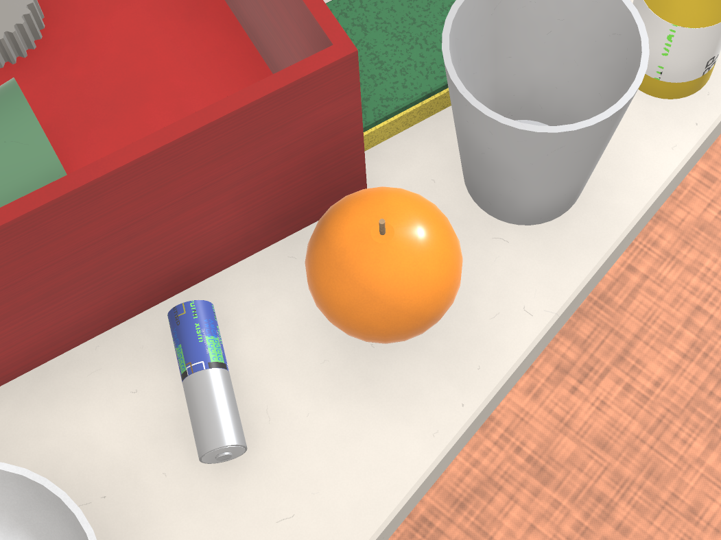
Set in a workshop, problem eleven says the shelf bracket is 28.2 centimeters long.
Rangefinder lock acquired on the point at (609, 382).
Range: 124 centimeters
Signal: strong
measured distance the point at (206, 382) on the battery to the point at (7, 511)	9.8 centimeters
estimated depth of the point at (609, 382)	124 centimeters
